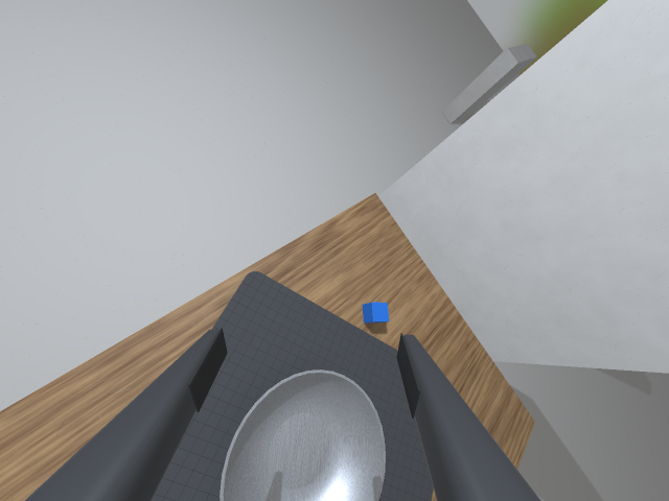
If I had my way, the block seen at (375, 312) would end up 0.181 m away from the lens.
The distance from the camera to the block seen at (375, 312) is 0.381 m.
